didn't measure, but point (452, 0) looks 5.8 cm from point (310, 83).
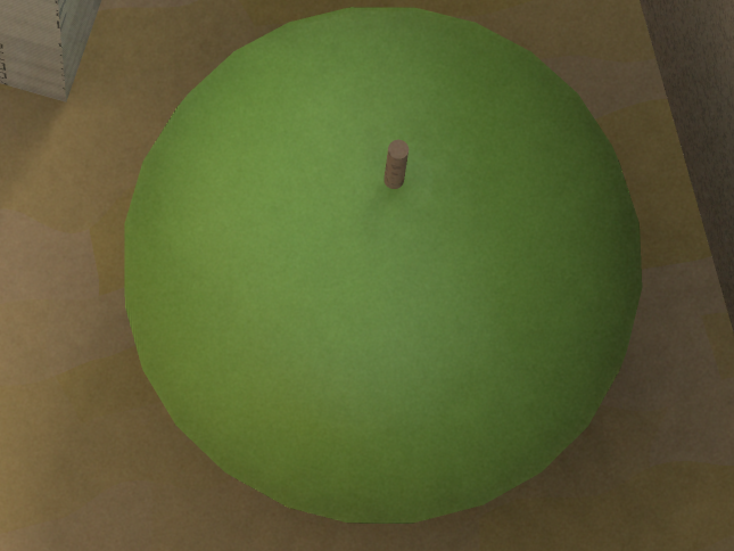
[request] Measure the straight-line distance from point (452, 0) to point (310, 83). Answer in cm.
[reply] approx. 7.3 cm
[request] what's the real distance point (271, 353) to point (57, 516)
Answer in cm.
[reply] approx. 6.1 cm
